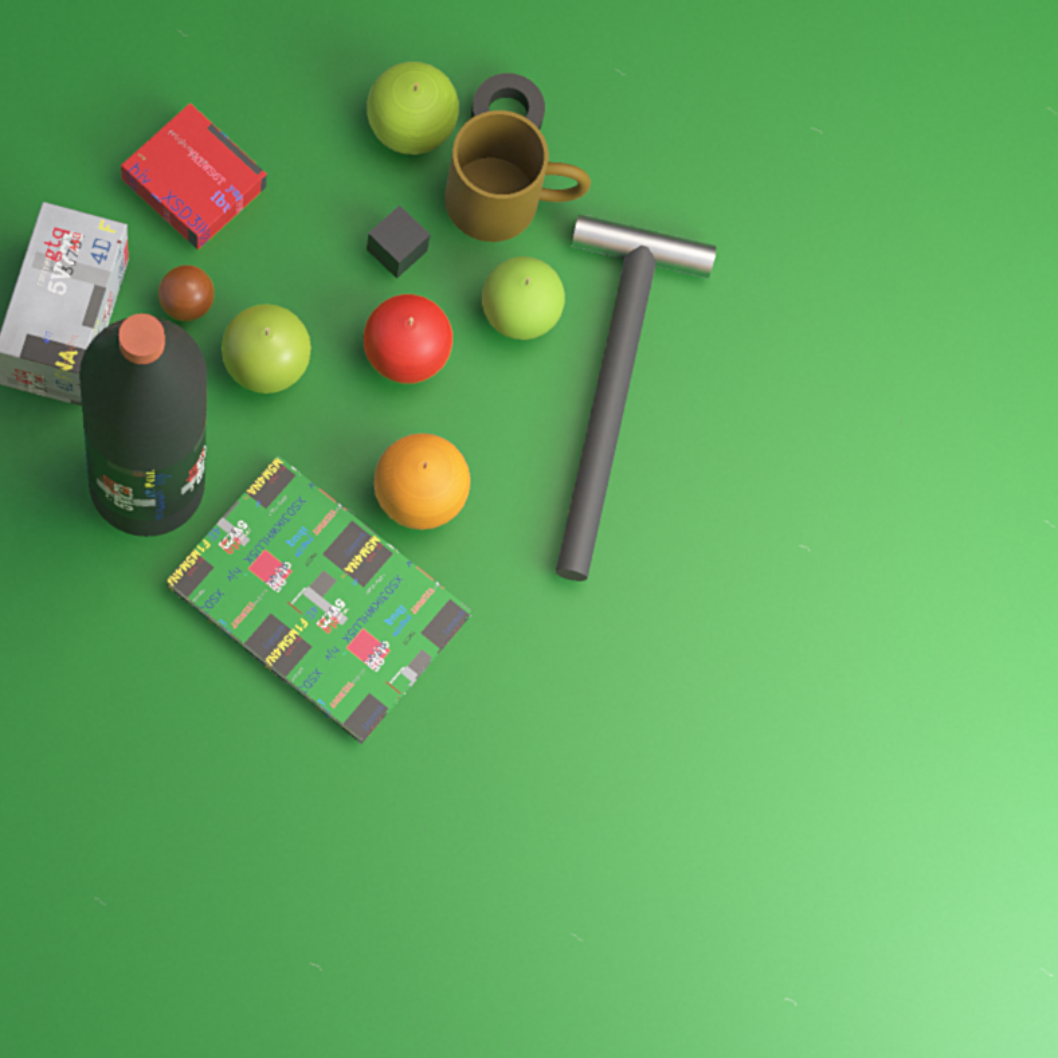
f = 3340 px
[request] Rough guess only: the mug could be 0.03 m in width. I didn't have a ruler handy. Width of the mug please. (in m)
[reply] 0.1 m
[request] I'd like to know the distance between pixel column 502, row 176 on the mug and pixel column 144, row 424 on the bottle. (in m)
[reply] 0.47 m
